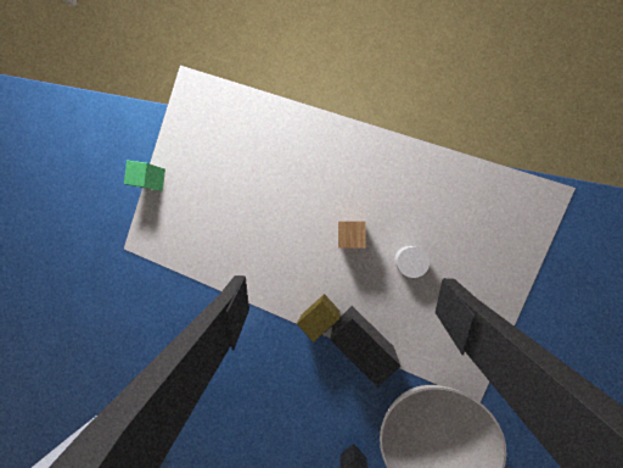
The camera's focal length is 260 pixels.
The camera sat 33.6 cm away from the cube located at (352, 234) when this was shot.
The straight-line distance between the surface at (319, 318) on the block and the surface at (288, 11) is 137.7 cm.
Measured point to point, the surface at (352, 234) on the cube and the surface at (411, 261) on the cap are 8.8 cm apart.
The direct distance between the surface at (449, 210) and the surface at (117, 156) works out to 52.9 cm.
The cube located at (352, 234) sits 33.6 cm from the camera.
